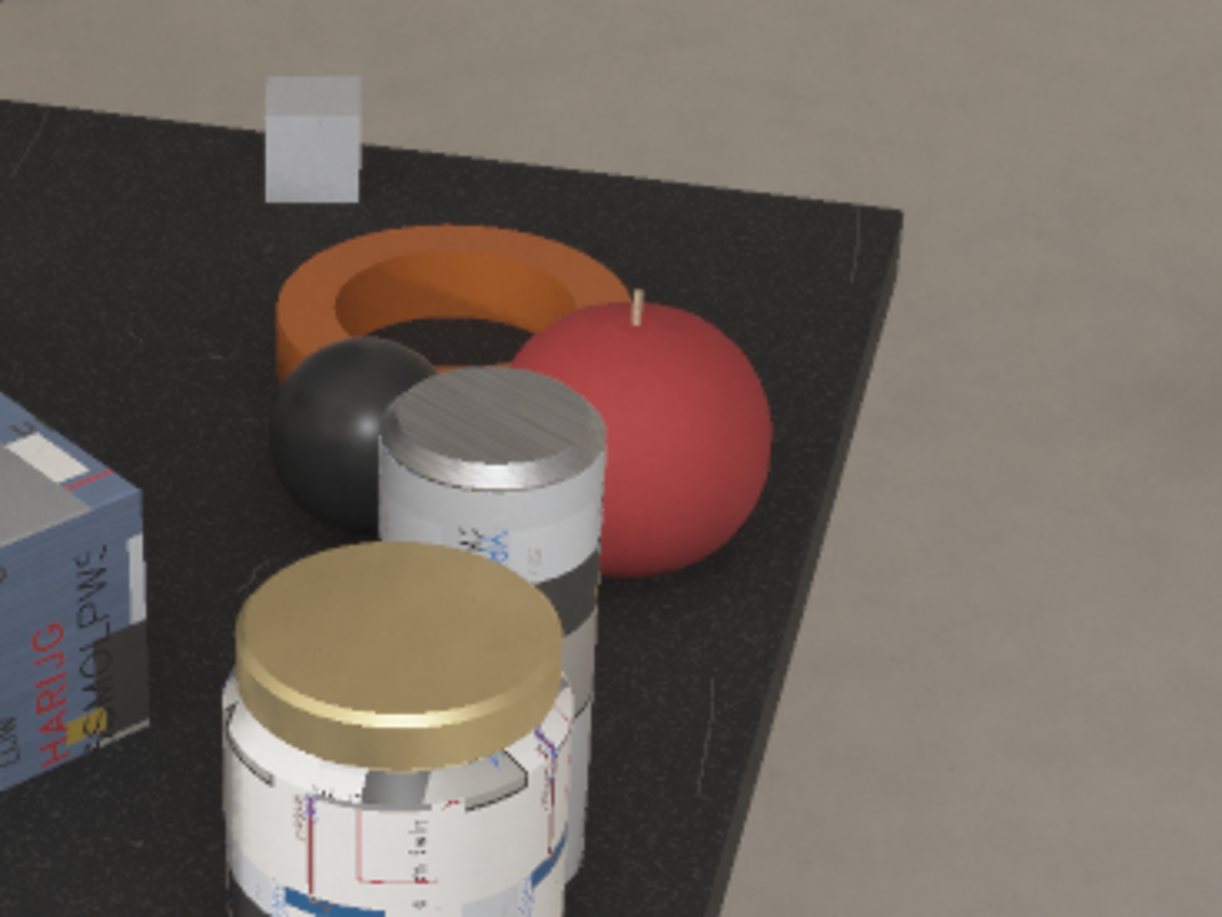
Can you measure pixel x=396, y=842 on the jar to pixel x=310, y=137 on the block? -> ~0.488 m
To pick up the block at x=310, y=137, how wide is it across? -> 0.031 m wide.
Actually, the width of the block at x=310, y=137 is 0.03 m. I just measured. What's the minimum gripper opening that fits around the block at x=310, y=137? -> 0.03 m
